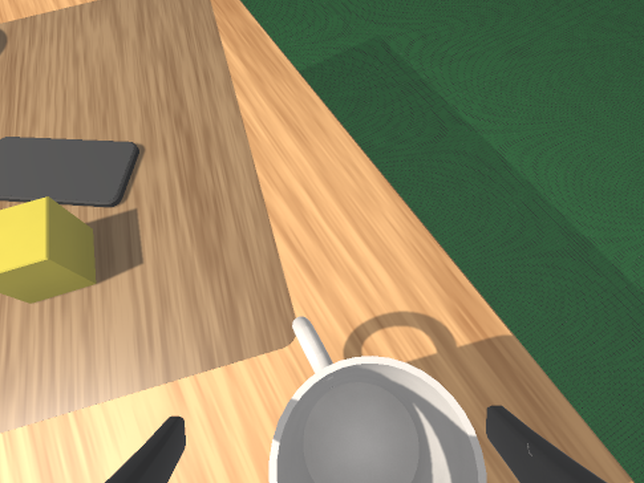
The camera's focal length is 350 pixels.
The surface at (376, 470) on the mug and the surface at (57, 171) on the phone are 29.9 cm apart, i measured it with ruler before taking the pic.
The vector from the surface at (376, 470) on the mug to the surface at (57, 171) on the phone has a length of 29.9 cm.
